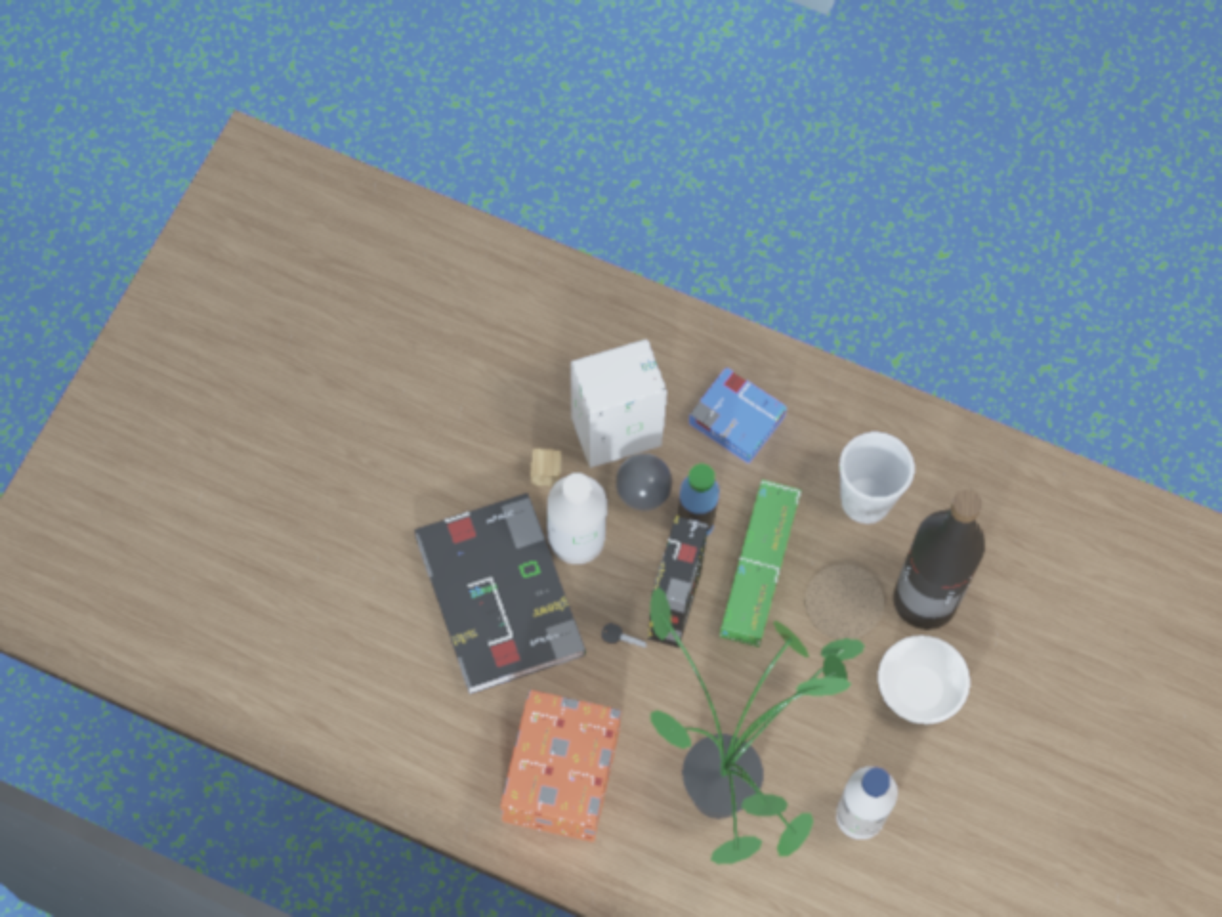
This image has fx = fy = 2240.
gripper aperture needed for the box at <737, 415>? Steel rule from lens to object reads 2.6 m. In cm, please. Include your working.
Distance = 260.0 cm, as given
Opposite edges: (706, 394), (768, 435)
Span in pixels = sqrt((768 - 706)**2 + (435 - 394)**2) = 74 px
True span = distance * span in pixels / focal length = 260.0 * 74 / 2240 = 8.6 cm
